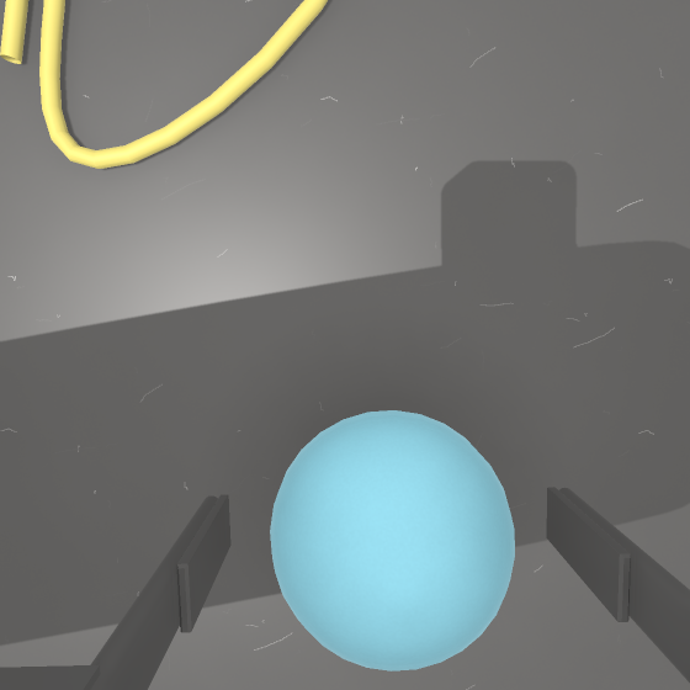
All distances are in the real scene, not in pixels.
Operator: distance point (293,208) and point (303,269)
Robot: ~2 cm
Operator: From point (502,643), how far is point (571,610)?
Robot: My estimate is 2.8 cm.
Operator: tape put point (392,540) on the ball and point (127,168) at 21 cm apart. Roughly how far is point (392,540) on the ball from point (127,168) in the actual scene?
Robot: Straight line: 21 cm.
